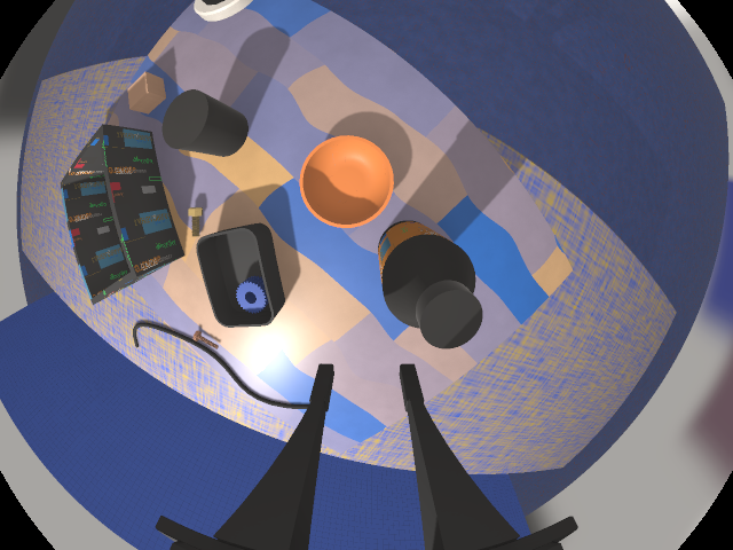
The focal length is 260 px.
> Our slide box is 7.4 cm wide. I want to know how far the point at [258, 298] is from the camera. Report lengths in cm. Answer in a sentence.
The point at [258, 298] sits about 24.7 cm away.
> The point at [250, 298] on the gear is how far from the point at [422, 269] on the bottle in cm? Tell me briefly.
Looks like 20 cm.
